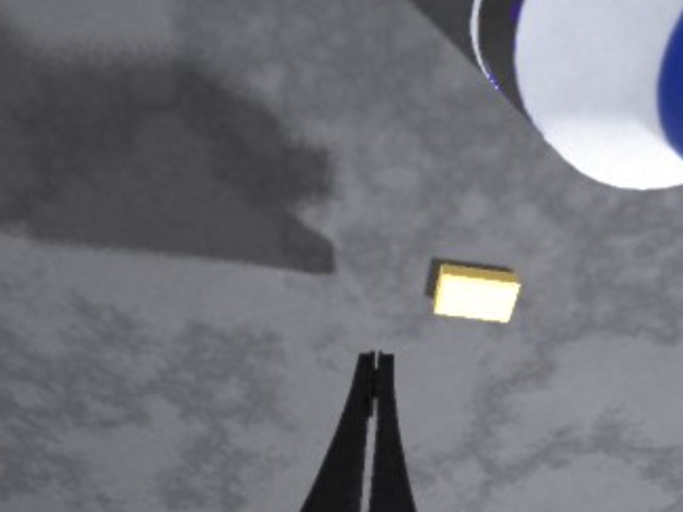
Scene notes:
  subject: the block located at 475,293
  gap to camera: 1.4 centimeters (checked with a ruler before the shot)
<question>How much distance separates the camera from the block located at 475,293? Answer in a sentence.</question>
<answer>1.4 centimeters can't be right. It looks like about 18.3 centimeters.</answer>
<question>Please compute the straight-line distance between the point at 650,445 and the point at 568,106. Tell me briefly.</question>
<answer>~24.4 centimeters</answer>
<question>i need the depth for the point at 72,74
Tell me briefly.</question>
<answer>Roughly 17.5 centimeters.</answer>
